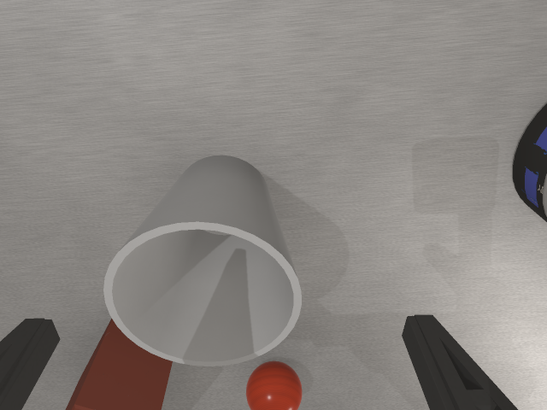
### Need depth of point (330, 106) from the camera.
18.7 centimeters.

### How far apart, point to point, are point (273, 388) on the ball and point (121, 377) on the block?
9.7 centimeters.

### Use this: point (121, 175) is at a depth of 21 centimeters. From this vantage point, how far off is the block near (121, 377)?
22.2 centimeters.

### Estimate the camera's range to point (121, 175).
21 centimeters.

